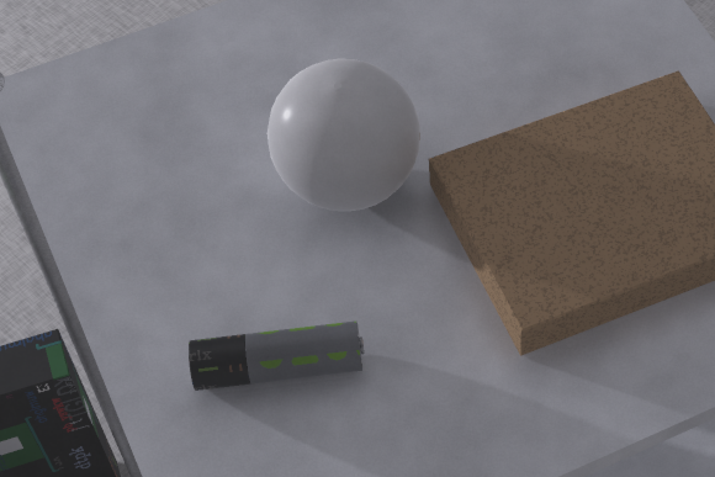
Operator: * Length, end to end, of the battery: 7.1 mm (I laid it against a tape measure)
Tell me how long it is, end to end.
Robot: That 7.1 mm doesn't fit this picture. I'd estimate 7.1 centimetres.
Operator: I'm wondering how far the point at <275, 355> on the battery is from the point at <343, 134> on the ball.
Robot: 9.6 centimetres.
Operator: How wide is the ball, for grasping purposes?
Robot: 6.5 centimetres.
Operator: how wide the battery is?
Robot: 2 centimetres.
